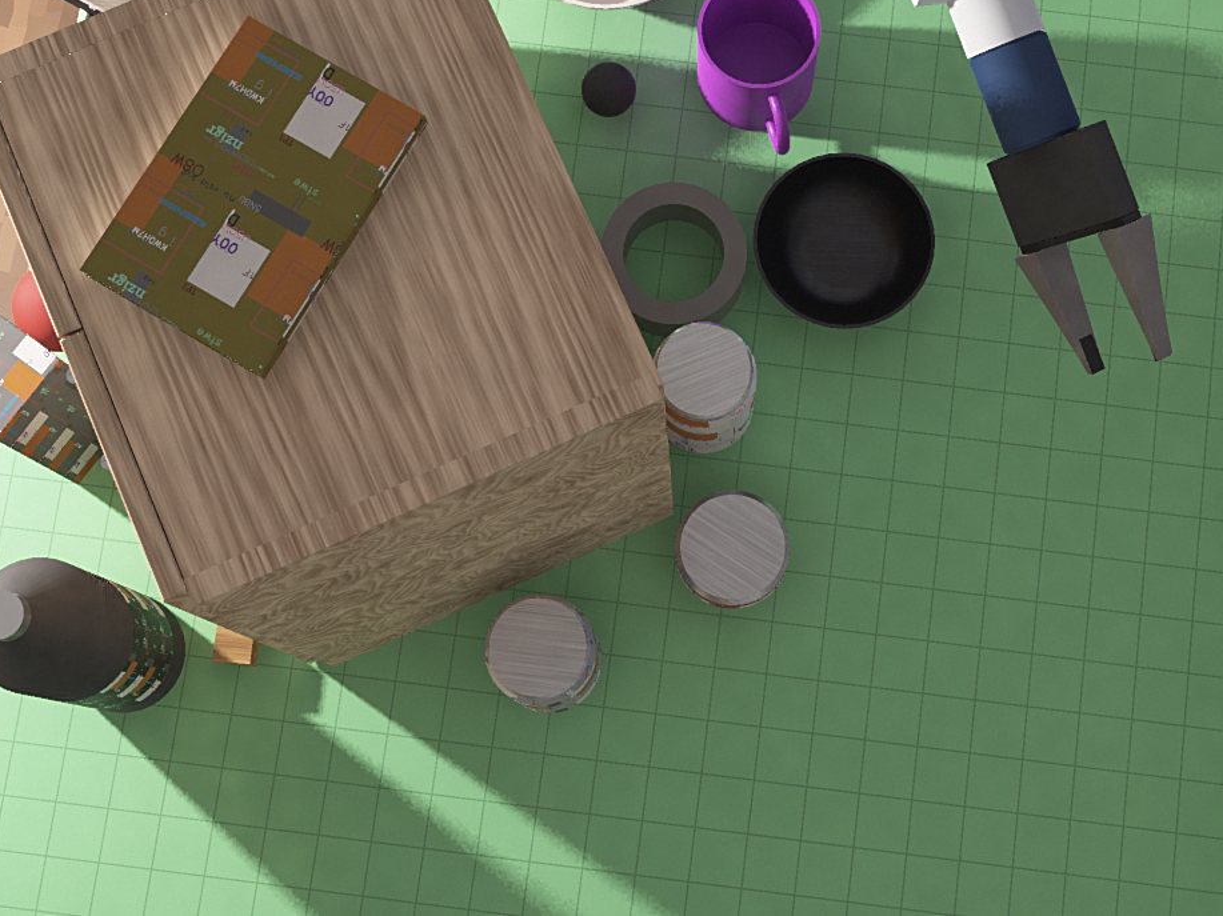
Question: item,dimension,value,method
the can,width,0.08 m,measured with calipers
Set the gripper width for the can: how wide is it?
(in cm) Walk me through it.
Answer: Physical size ≈ 8.0 cm (given)
No estimate is needed, so the answer is 8.0 cm.
